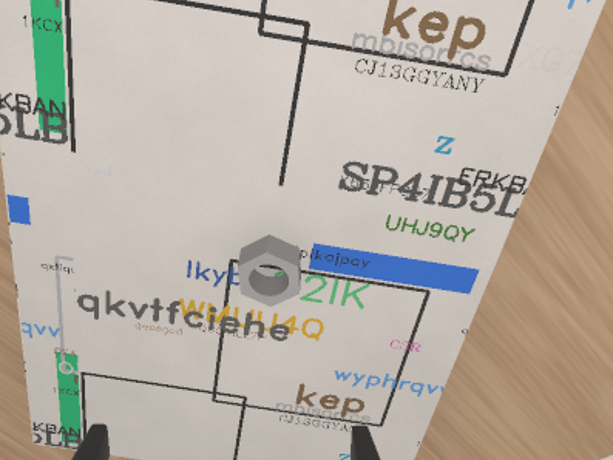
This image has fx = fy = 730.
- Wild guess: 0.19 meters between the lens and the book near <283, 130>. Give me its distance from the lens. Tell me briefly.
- The distance from the camera to the book near <283, 130> is 0.215 meters.
